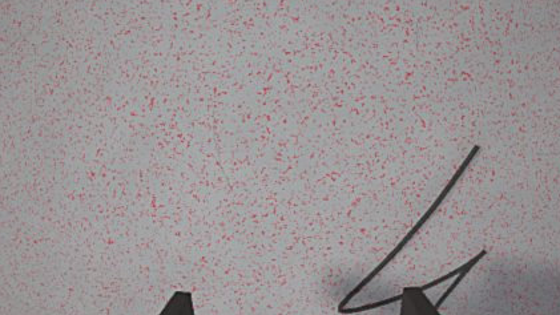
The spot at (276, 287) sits 19.2 cm from the camera.
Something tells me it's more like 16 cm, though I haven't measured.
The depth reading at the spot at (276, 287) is 19.2 cm.
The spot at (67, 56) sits 17.5 cm from the camera.
